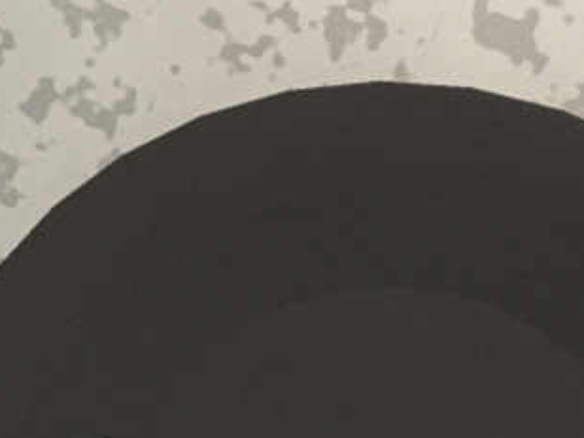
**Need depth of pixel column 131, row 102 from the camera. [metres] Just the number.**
0.187

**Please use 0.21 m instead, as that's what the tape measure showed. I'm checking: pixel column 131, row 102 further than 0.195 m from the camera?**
Yes.

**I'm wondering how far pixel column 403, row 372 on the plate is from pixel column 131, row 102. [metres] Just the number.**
0.108

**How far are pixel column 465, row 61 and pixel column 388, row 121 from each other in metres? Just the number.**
0.031

